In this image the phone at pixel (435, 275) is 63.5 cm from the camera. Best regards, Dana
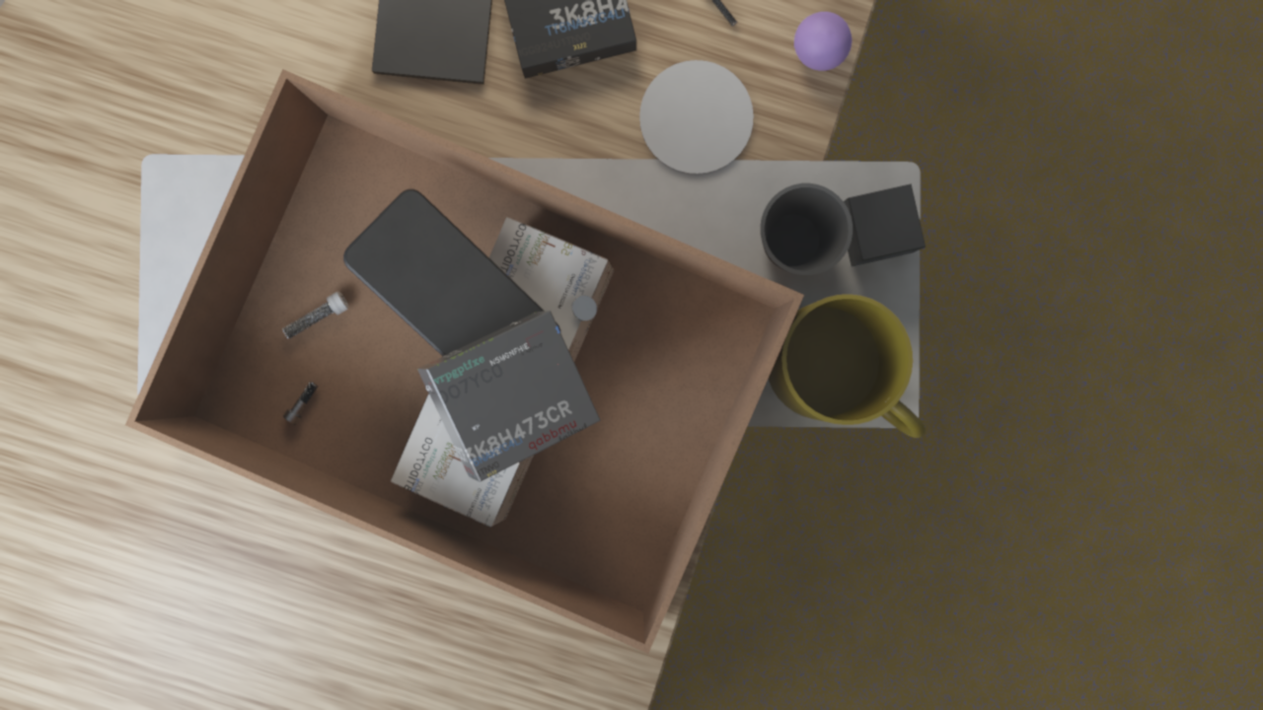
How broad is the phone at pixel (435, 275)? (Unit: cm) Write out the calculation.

Distance ≈ 63.5 cm (given)
Endpoints: (404, 321), (476, 246)
Span in the image = √((476 − 404)² + (321 − 246)²) = 104 px
Focal length ≈ 1260 px
True span = distance × span in the image ÷ focal length = 63.5 × 104 ÷ 1260 = 5.2 cm
